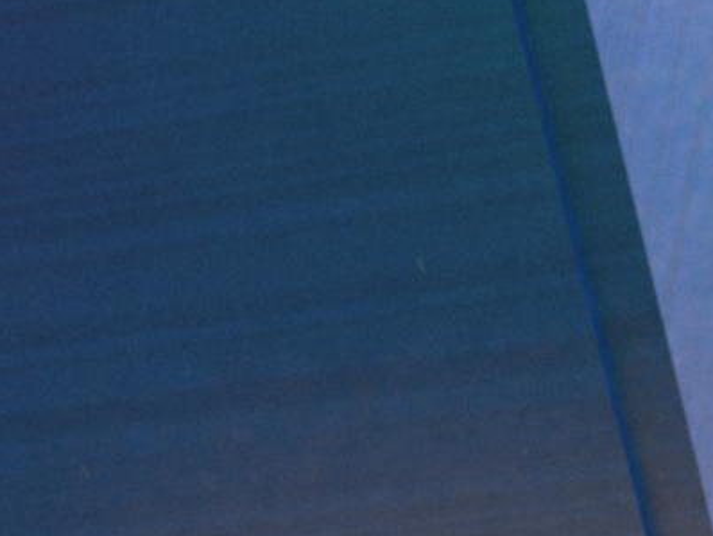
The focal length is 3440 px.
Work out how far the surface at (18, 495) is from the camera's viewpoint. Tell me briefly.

Maybe 16.4 in.

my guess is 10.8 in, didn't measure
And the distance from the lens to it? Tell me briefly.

16.4 in, roughly.

